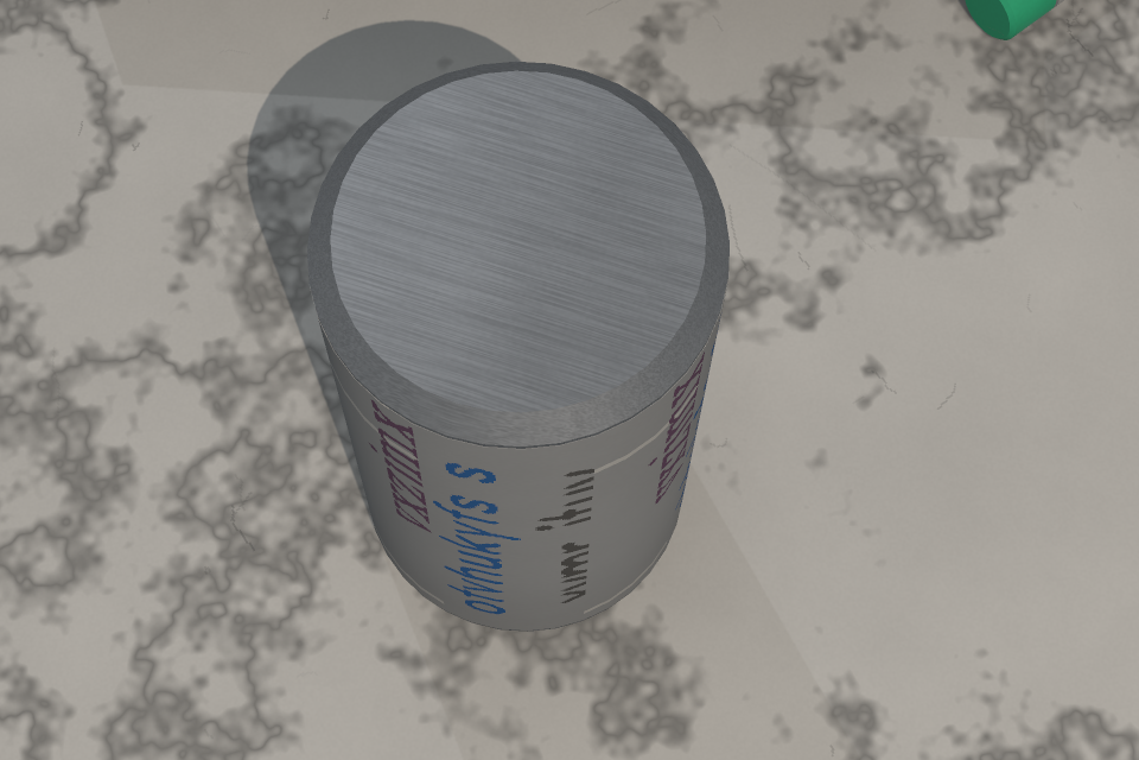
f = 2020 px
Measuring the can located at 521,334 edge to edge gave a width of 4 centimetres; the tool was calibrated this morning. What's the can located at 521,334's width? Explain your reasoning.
Real size ≈ 4.0 cm (given)
Answer: 4.0 cm
